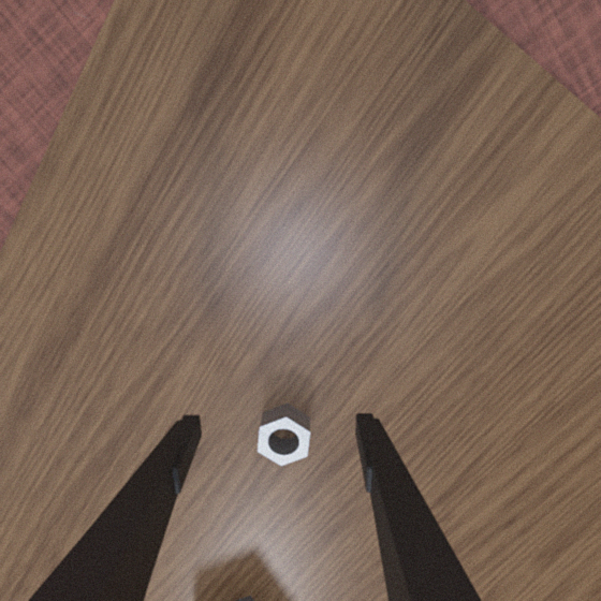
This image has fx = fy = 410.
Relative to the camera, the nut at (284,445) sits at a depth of 16.5 centimetres.
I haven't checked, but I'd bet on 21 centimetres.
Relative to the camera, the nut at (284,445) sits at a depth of 16.5 centimetres.
